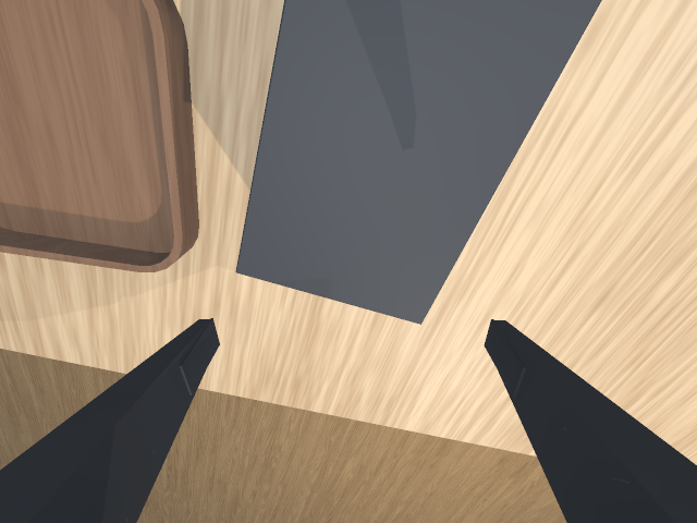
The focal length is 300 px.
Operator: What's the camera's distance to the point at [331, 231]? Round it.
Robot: The depth is 15 centimeters.
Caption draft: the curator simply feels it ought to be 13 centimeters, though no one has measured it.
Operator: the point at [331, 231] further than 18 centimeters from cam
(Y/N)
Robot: N.
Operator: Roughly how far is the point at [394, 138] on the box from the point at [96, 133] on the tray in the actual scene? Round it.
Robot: I get 21 centimeters.
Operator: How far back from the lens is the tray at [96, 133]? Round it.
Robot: Estimated at 21 centimeters.
